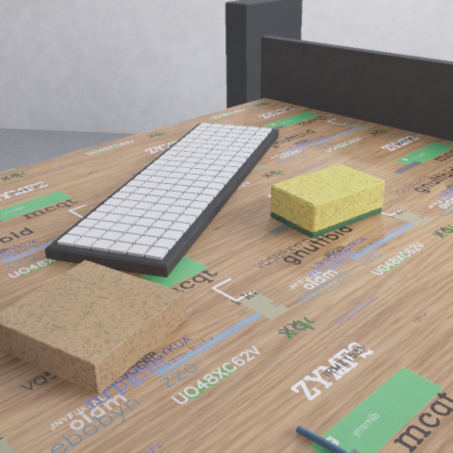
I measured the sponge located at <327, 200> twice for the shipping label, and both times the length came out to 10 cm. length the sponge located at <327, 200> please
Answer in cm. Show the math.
True span ≈ 10.0 cm (given)
So the length is 10.0 cm.
